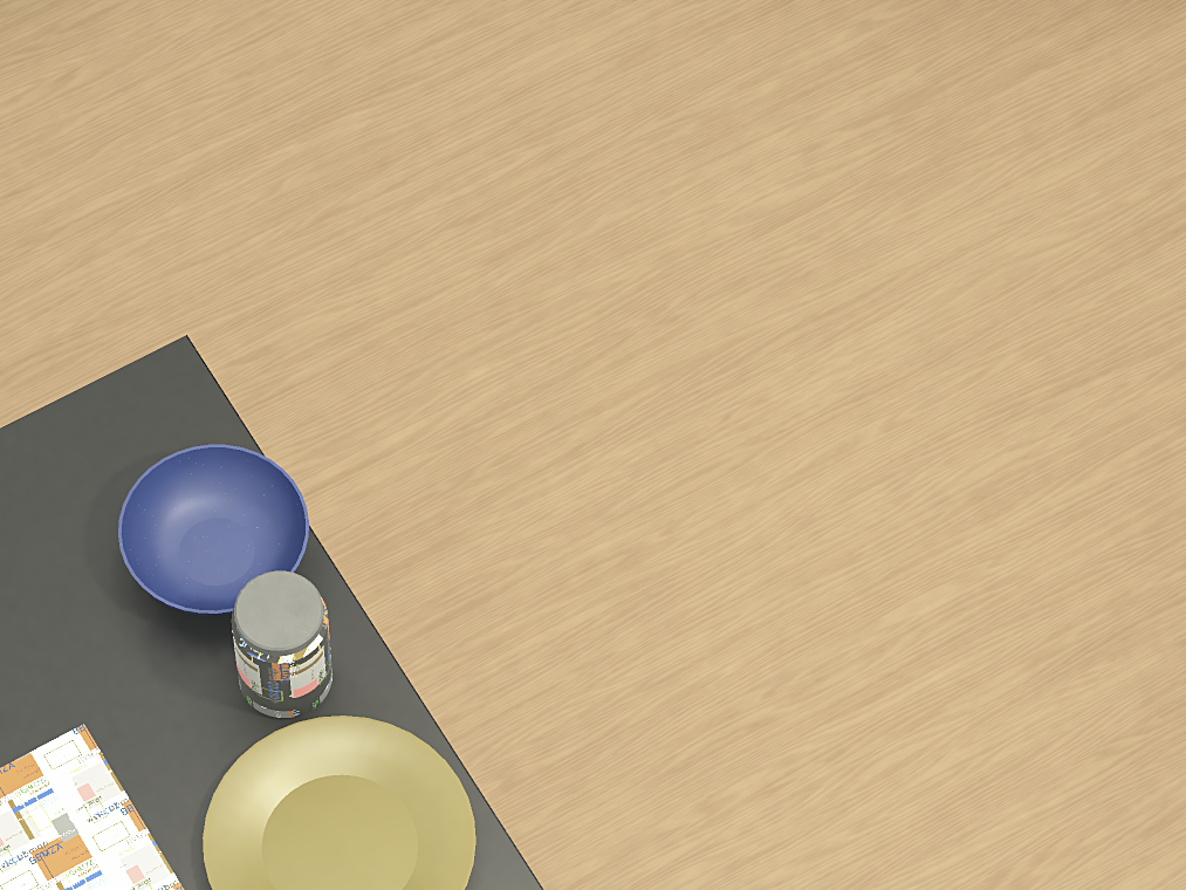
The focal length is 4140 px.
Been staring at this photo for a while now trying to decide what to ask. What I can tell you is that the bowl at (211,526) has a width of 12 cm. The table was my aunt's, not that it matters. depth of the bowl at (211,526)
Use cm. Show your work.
True size = 12.0 cm, as given
Edges: (133, 577), (288, 476)
Apparent size = sqrt((288 - 133)^2 + (577 - 476)^2) = 185 px
Depth = focal length * true size / apparent size = 4140 * 12.0 / 185 = 268.5 cm
